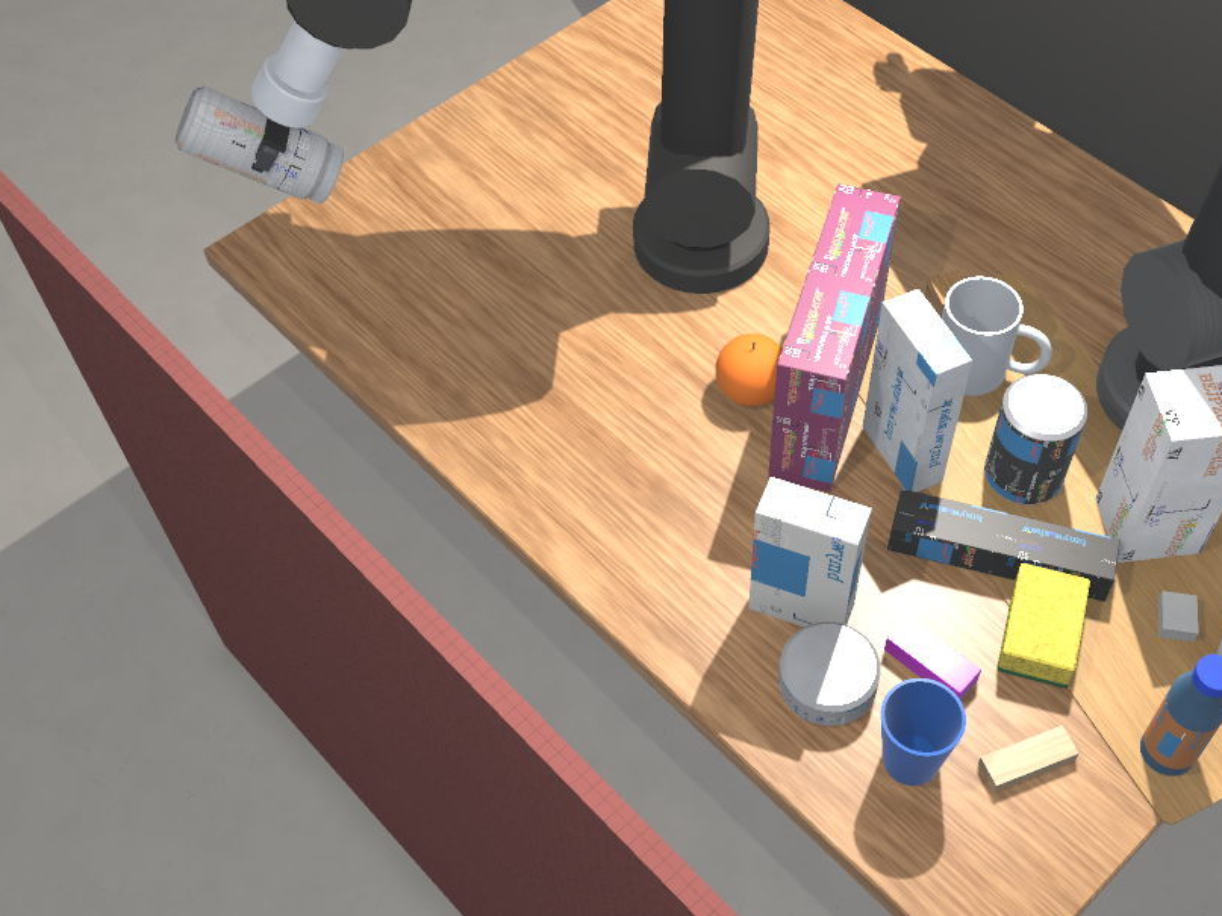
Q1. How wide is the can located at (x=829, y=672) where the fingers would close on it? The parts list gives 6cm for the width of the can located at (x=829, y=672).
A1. 6cm

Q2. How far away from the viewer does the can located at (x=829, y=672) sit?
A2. Approximately 93cm

